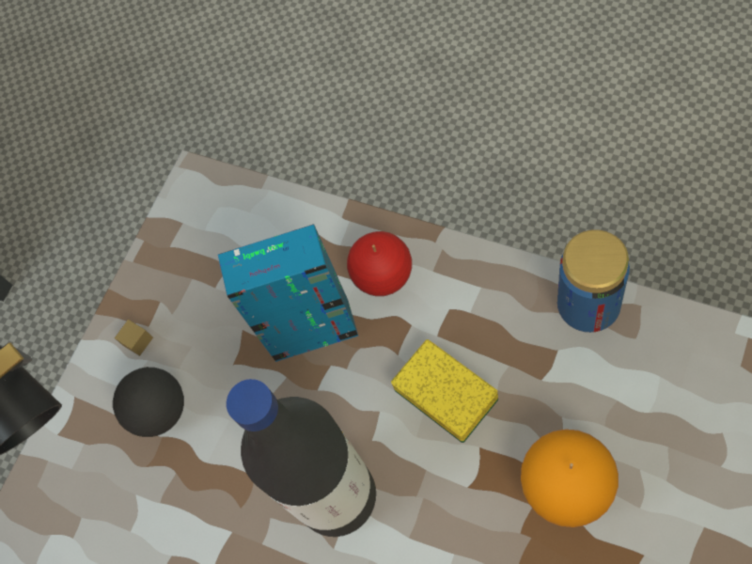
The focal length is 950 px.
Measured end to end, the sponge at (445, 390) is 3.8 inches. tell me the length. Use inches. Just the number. 3.8
